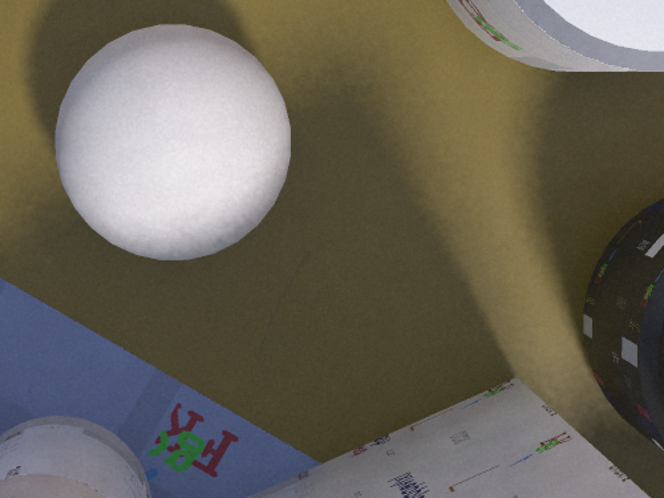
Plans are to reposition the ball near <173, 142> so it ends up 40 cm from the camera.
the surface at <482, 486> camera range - 49 cm
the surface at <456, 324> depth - 59 cm
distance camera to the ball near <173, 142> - 52 cm
